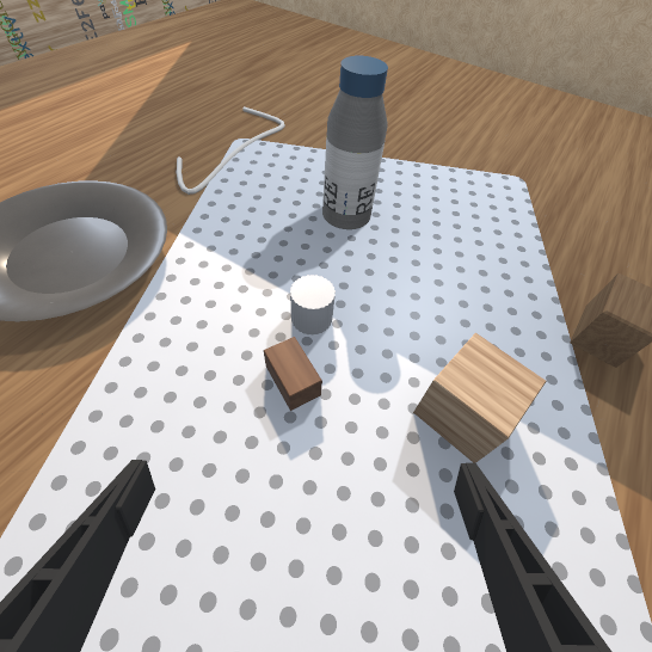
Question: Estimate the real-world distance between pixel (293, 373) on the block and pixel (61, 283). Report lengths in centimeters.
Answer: 18.1 cm

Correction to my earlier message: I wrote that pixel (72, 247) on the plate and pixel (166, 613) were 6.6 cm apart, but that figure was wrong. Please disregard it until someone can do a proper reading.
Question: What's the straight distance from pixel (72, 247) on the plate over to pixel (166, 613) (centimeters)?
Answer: 24.9 cm

